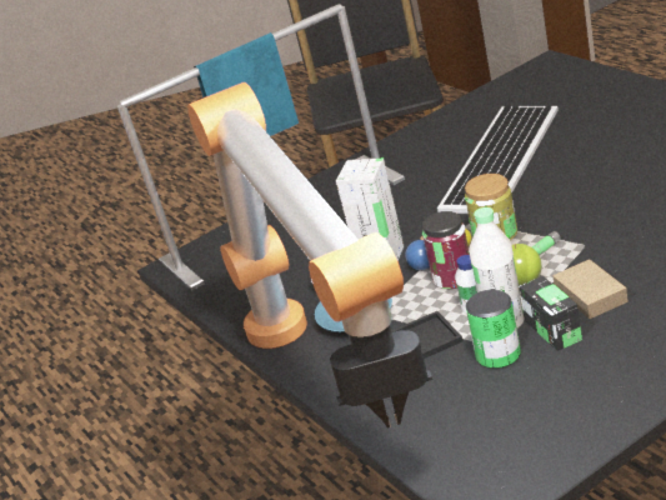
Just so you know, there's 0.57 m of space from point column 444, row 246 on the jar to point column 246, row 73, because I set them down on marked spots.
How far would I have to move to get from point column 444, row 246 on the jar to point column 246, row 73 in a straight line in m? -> 0.57 m
